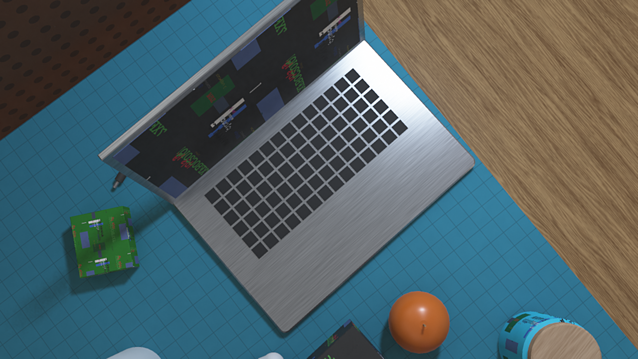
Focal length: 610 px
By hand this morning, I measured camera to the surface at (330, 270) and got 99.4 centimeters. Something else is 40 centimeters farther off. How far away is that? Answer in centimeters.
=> It works out to 139.4 centimeters.
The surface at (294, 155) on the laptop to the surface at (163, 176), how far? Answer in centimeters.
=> It comes to 22.4 centimeters.
